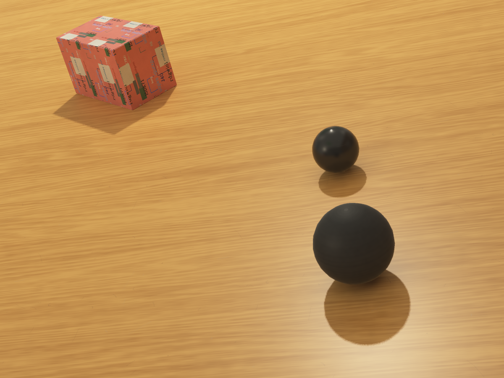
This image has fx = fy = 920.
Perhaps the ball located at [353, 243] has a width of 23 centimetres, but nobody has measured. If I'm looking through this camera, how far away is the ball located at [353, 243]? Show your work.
Real size ≈ 5.5 cm
Edges: (313, 243), (394, 243)
Apparent size = 394 − 313 = 81 px
Distance = focal length × real size ÷ apparent size = 920 × 5.5 ÷ 81 = 62.5 cm
